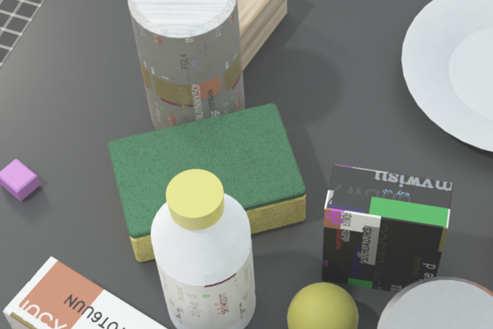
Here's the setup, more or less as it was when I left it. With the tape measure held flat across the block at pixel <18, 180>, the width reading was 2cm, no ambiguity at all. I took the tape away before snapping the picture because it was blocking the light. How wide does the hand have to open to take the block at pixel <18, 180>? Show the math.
Actual span ≈ 2.0 cm (given)
So the width is 2.0 cm.
